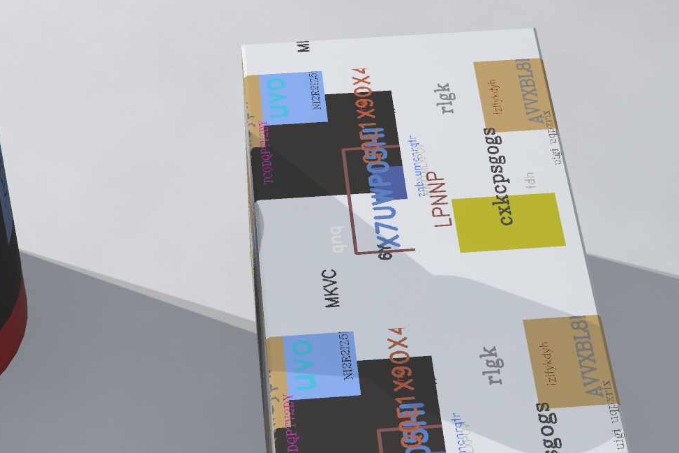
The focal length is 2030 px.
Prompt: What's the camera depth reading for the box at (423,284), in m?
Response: about 0.433 m

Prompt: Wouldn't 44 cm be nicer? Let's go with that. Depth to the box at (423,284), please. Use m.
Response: about 0.433 m

